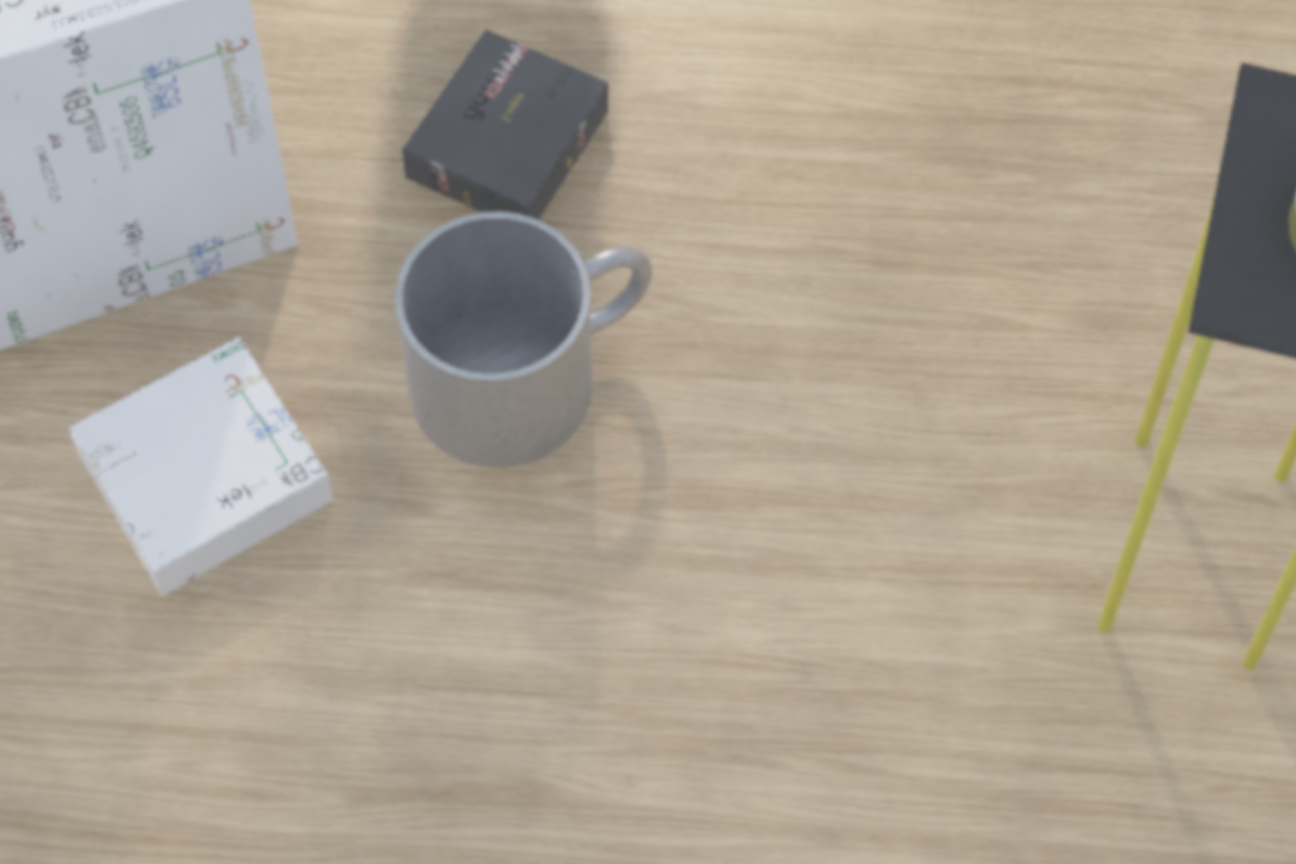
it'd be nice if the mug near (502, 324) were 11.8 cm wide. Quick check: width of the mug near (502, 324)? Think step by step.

Depth ≈ 123.3 cm
Edges: (398, 311), (590, 367)
Size in pixels = √((590 - 398)² + (367 - 311)²) = 200 px
Focal length ≈ 2690 px
Actual size = depth × size in pixels / focal length = 123.3 × 200 / 2690 = 9.2 cm
